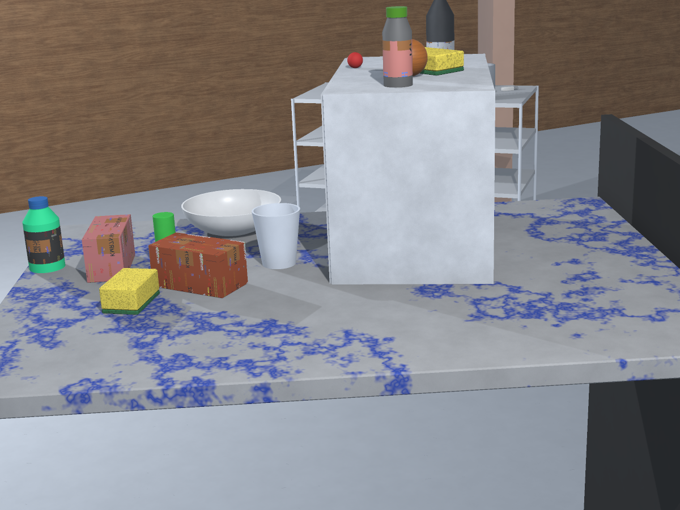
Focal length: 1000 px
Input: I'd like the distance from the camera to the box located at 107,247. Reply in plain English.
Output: The depth of the box located at 107,247 is 1.54 m.
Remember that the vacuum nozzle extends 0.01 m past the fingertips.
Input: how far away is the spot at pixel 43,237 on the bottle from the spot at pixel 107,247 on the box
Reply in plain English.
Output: The 3D distance between the spot at pixel 107,247 on the box and the spot at pixel 43,237 on the bottle comes to 0.13 m.
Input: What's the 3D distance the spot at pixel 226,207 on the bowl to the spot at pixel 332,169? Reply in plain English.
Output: The 3D distance between the spot at pixel 226,207 on the bowl and the spot at pixel 332,169 comes to 0.45 m.
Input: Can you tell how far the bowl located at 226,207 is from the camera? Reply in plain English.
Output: The distance from the camera to the bowl located at 226,207 is 1.85 m.
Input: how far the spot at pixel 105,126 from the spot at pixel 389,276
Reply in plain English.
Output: The distance from the spot at pixel 105,126 to the spot at pixel 389,276 is 3.51 m.
